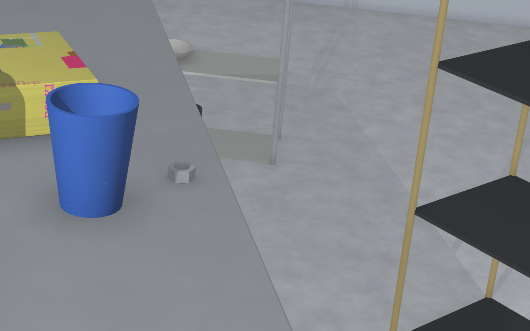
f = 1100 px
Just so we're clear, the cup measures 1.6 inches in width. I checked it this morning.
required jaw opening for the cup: 1.6 inches
